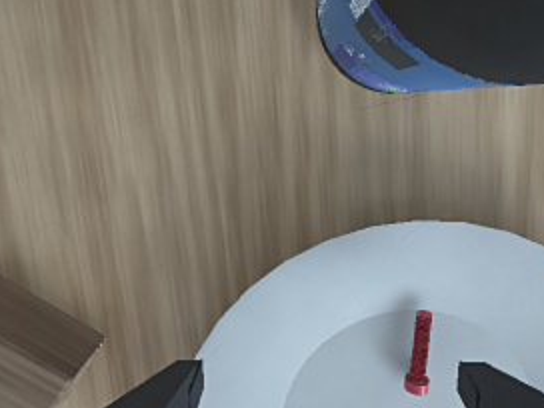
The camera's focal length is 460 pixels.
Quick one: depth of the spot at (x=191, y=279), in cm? 18.2 cm.
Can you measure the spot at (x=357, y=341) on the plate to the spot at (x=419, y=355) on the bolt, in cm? 2.3 cm.
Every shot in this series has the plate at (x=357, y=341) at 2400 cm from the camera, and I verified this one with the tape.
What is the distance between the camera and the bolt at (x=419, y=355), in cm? 17.1 cm.
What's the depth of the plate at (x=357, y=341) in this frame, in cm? I think there's been a mix-up: it looks like 18 cm, not 2400 cm.
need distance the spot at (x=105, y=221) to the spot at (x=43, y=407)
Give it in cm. 6.5 cm.
